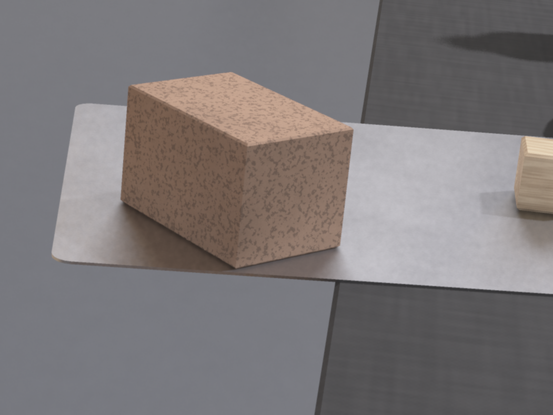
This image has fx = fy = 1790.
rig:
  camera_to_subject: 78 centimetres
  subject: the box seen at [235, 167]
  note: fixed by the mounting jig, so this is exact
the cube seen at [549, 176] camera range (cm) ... 89.1
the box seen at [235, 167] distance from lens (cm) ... 78
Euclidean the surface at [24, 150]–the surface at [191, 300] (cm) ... 71.7
